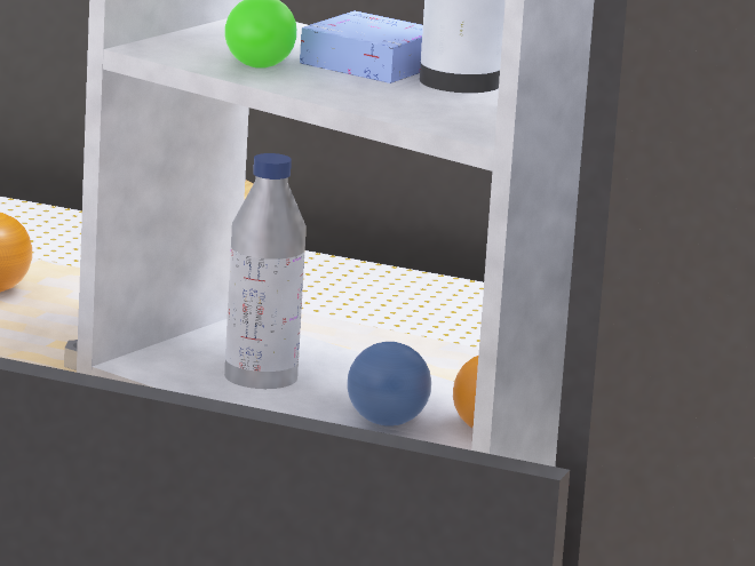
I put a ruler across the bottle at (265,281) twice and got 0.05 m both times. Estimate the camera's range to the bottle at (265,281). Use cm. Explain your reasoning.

Actual span = 5.0 cm (from the question)
Edge pixels: (230, 269), (303, 273)
Apparent span = √((303 − 230)² + (273 − 269)²) = 73 px
Focal length ≈ 3360 px
Distance = focal length × actual span ÷ apparent span = 3360 × 5.0 ÷ 73 = 230.1 cm
